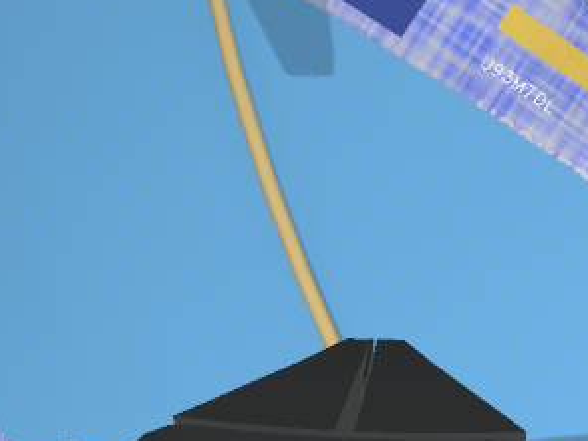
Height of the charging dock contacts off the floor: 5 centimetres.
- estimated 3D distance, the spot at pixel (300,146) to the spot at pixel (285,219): 2.5 centimetres
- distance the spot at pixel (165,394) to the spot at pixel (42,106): 12.2 centimetres
